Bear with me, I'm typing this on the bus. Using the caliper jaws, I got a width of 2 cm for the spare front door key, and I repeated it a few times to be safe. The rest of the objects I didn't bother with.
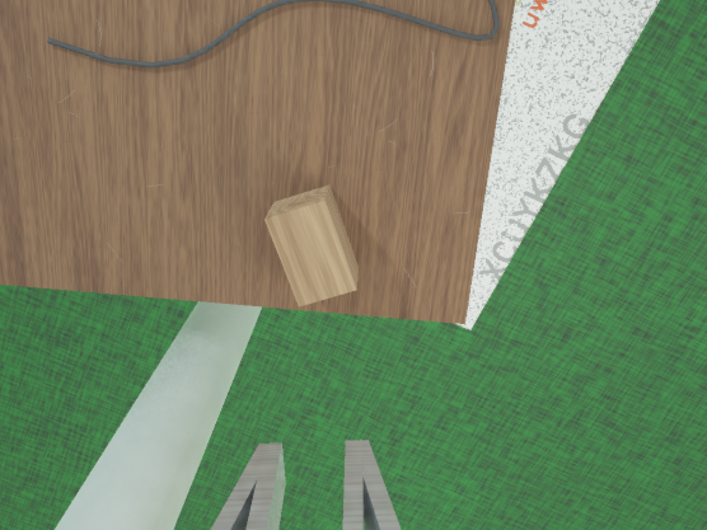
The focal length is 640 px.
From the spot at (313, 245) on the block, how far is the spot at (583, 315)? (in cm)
89.7 cm
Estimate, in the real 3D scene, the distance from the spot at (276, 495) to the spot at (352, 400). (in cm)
115 cm
